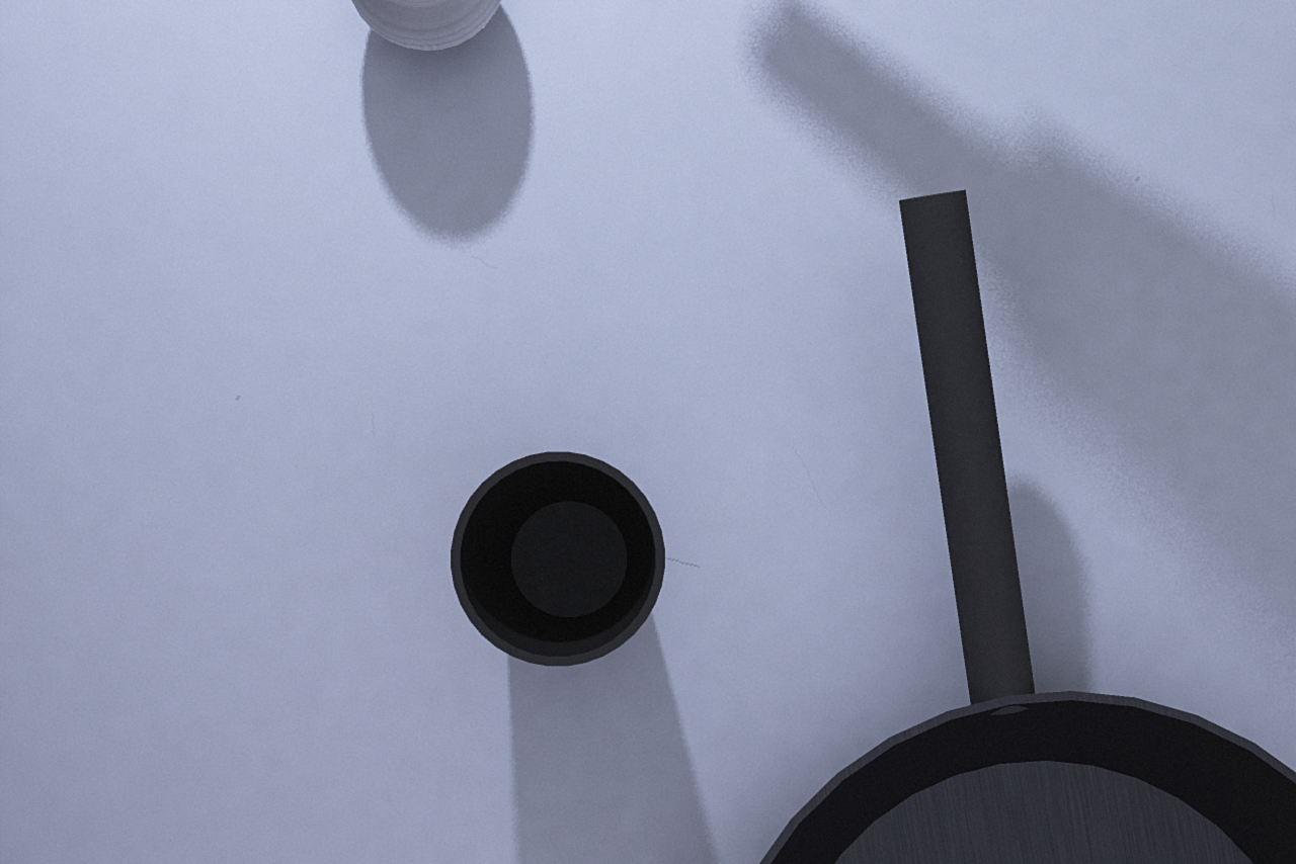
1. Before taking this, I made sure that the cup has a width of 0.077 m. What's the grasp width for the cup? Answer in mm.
77 millimetres
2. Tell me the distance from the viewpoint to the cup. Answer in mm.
approximately 769 millimetres
